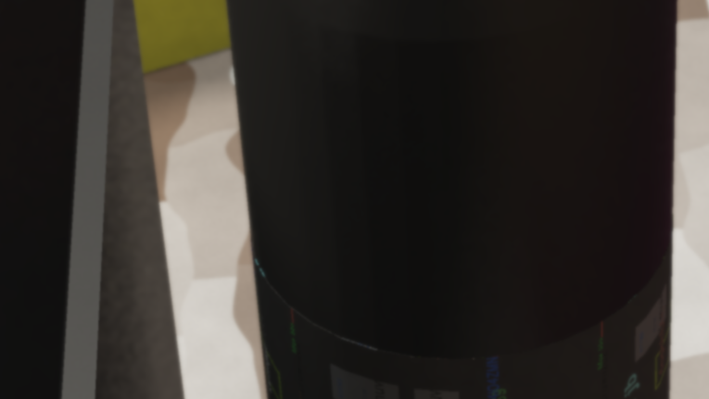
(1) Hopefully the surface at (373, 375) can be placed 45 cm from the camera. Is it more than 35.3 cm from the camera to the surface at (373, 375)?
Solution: yes
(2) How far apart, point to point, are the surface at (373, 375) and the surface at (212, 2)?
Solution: around 34.1 cm
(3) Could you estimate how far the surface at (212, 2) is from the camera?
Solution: around 87.5 cm
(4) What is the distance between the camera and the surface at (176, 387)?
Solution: around 62.4 cm
